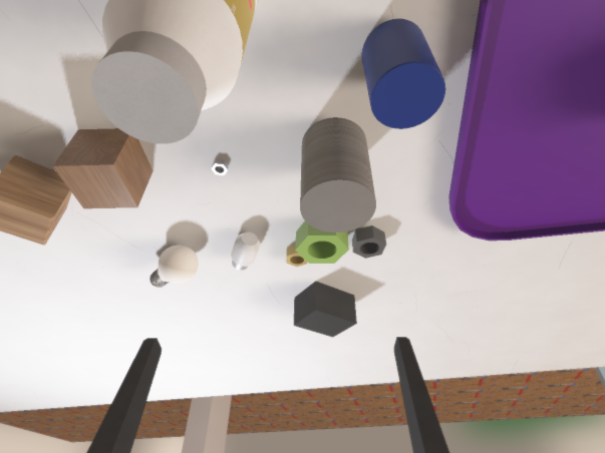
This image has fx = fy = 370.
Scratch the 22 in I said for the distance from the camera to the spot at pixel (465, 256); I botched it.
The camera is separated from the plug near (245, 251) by 12 in.
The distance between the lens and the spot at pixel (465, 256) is 13 in.
